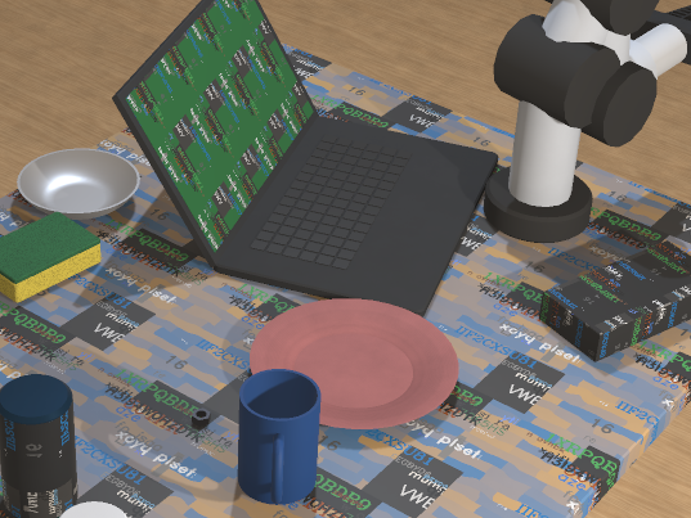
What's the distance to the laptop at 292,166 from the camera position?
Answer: 1.97m.
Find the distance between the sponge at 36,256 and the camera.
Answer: 1.75m.
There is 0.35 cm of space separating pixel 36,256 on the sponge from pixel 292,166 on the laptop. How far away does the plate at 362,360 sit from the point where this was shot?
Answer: 1.68m.
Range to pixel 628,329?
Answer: 1.71m.
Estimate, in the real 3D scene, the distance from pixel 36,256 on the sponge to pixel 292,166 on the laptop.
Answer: Roughly 0.35m. The 0.35 cm figure must have the wrong number or unit.
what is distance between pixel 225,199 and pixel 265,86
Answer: 0.2m.
